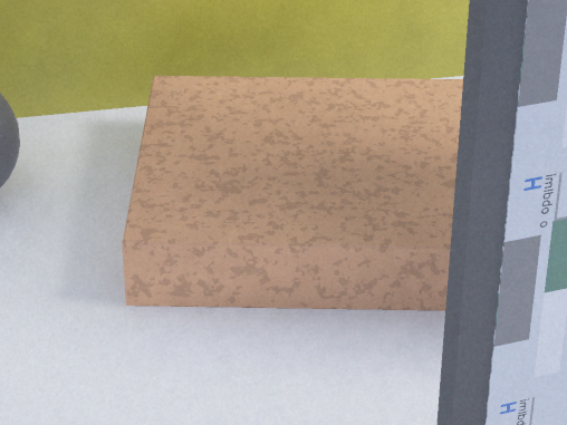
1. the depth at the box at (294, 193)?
I'd say 612 mm.
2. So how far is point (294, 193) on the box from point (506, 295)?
Straight line: 263 mm.
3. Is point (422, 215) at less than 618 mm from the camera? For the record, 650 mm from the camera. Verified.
No
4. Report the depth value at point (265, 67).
791 mm from the camera.
